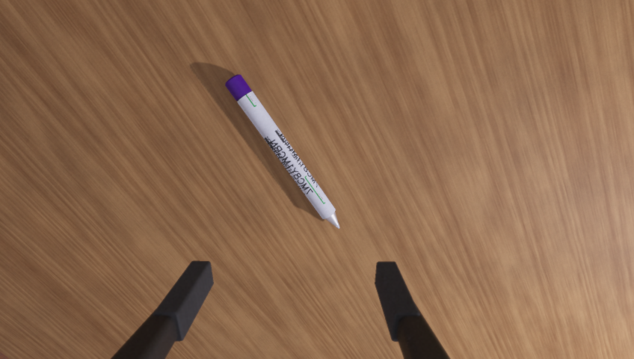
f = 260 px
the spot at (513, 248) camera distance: 0.234 m
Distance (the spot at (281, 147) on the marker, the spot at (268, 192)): 0.045 m
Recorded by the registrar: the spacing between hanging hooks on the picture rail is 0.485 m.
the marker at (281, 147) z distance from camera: 0.188 m
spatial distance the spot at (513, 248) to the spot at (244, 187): 0.244 m
